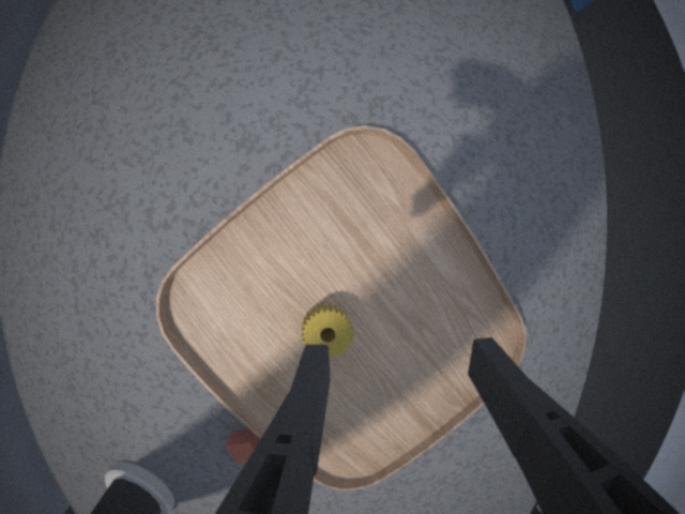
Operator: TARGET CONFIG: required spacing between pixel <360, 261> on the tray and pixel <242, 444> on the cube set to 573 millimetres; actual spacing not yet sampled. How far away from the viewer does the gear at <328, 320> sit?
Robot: About 213 millimetres
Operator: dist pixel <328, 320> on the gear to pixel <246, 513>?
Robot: About 179 millimetres
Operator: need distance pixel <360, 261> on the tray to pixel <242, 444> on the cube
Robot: About 189 millimetres
